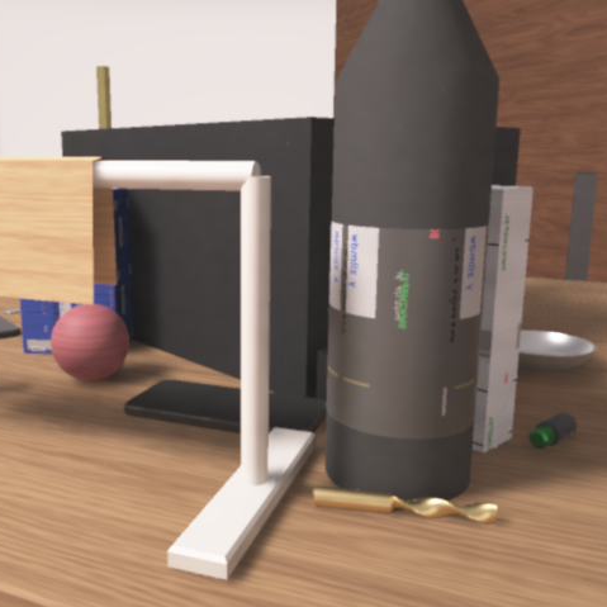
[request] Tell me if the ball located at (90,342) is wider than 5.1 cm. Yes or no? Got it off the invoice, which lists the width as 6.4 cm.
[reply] yes
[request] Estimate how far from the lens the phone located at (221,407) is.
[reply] 52 cm
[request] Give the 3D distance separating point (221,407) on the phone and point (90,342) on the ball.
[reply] 13 cm
